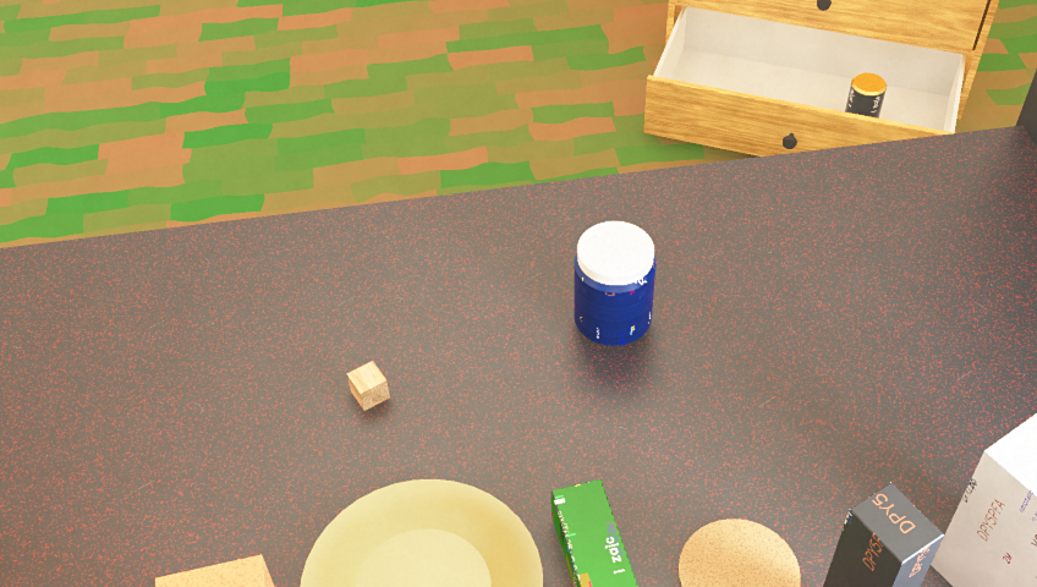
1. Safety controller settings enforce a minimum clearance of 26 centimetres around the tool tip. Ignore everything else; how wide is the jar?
roughly 7.2 centimetres
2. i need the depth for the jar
roughly 105.3 centimetres
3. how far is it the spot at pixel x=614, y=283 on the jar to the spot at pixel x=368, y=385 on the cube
roughly 24 centimetres
